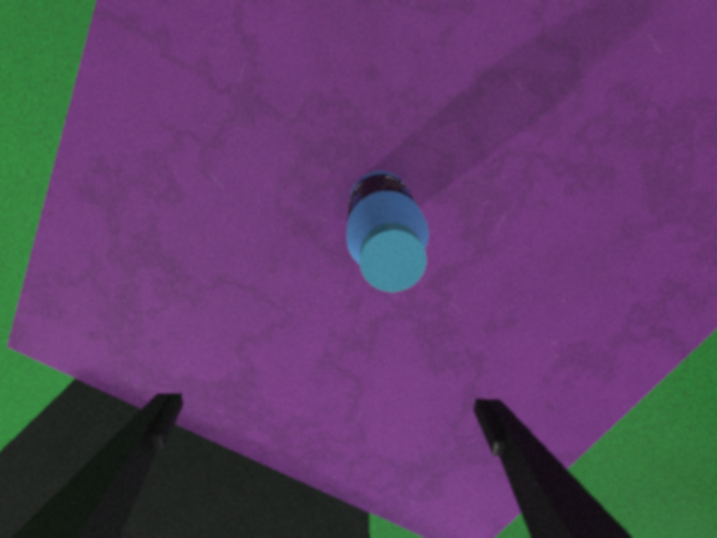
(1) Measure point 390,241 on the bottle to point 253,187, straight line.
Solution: 0.16 m
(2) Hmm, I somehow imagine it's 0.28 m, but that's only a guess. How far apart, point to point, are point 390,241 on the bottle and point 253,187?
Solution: 0.16 m
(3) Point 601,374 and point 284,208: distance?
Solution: 0.298 m
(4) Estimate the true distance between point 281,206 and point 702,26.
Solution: 0.291 m
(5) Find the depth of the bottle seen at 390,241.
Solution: 0.187 m
